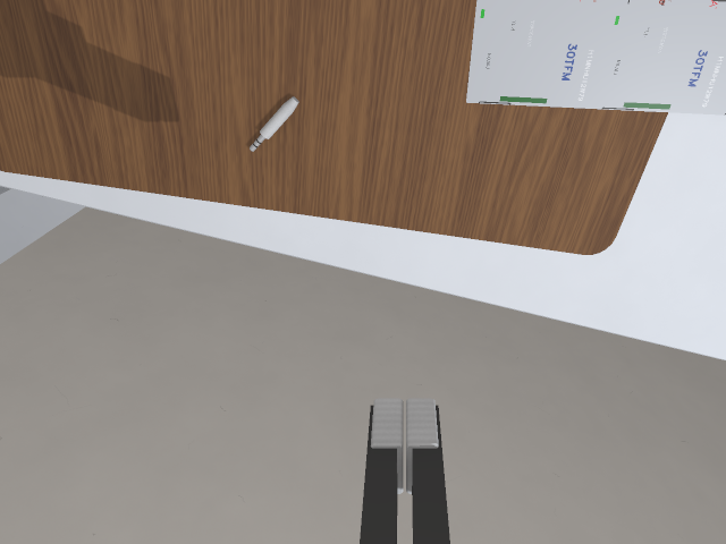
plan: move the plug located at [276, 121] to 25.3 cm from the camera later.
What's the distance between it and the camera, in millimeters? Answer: It's 301 mm away.
